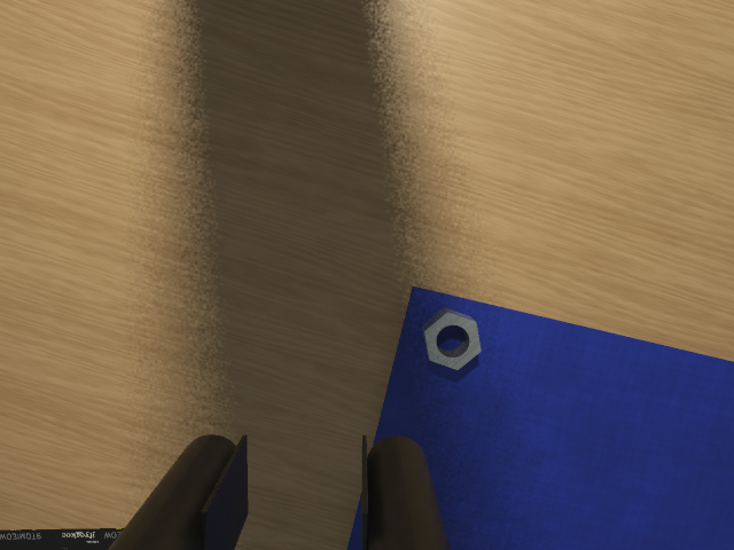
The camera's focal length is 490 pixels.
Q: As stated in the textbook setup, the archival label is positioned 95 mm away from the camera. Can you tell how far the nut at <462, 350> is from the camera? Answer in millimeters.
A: Approx. 244 mm
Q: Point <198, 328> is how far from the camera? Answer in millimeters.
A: Approx. 256 mm
